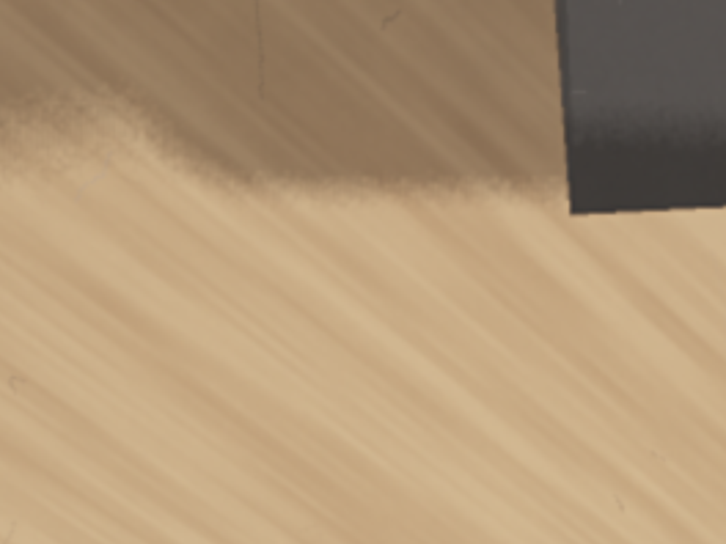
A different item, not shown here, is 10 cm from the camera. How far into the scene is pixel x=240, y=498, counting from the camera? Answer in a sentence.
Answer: The distance between the lens and pixel x=240, y=498 is 32.8 cm.
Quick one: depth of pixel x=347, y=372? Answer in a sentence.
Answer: The distance between the lens and pixel x=347, y=372 is 31.1 cm.
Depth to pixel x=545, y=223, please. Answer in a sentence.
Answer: The distance from the camera to pixel x=545, y=223 is 29 cm.
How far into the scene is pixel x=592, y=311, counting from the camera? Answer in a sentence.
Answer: In camera coordinates, pixel x=592, y=311 has a depth of 29.8 cm.
